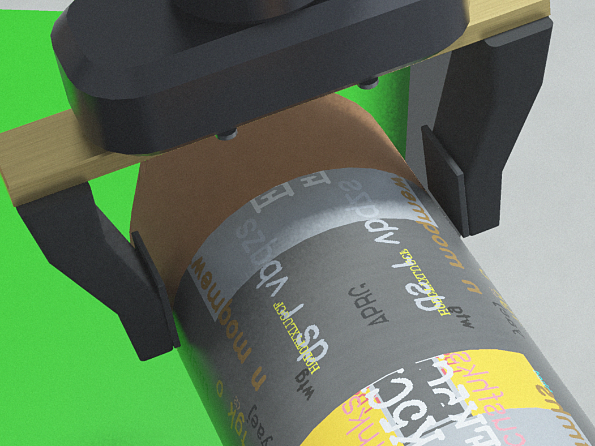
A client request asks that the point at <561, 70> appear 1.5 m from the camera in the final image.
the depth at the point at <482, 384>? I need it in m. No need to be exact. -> 0.37 m
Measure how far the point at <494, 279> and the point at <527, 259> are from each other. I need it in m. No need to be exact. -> 0.05 m
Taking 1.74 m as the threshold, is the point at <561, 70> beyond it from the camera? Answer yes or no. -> Yes
